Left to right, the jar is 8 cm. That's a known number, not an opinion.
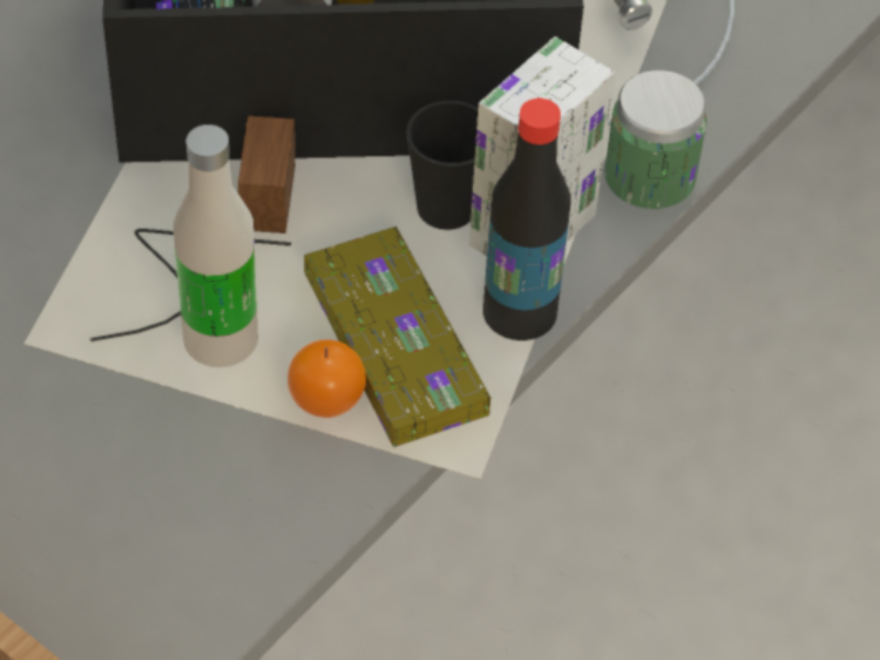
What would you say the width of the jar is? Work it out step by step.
Actual size = 8.0 cm (given)
No estimate is needed, so the answer is 8.0 cm.
